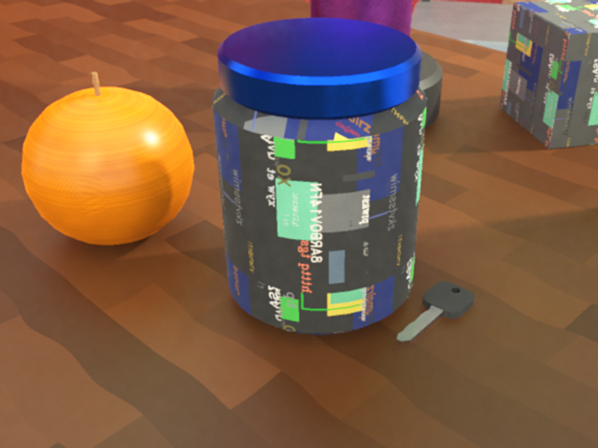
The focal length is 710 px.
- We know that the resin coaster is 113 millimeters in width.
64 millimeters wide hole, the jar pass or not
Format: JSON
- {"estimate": false}
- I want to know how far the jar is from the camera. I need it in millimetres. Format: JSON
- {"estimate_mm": 240}
